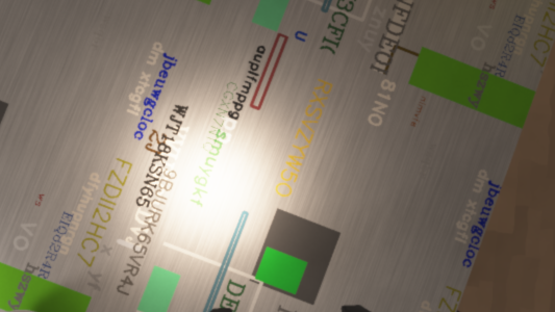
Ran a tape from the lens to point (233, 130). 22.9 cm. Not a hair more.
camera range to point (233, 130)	22.9 cm
